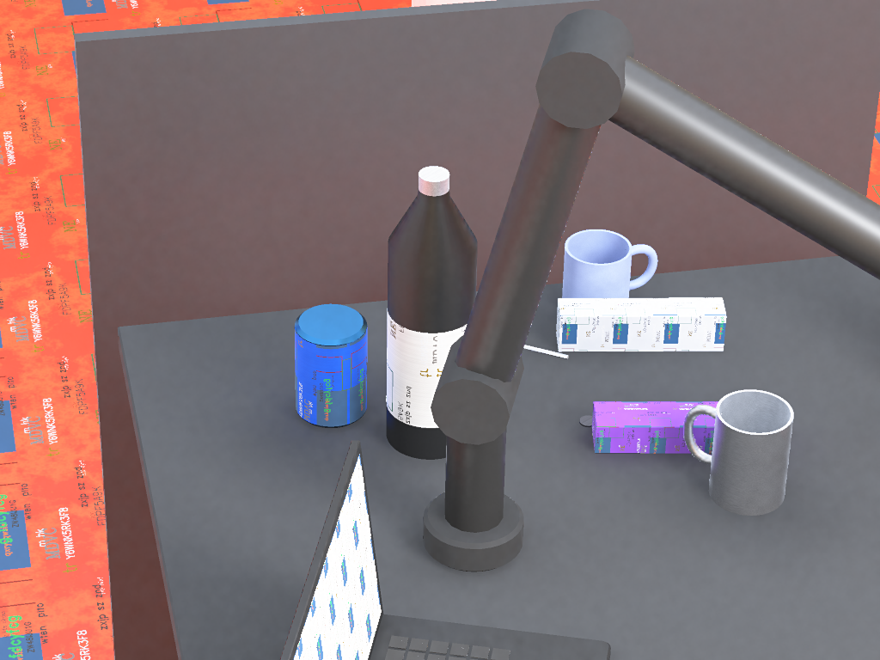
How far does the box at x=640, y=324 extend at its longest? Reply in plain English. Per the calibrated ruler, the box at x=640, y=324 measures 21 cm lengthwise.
It's 21 cm, as stated.

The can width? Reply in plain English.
8 cm

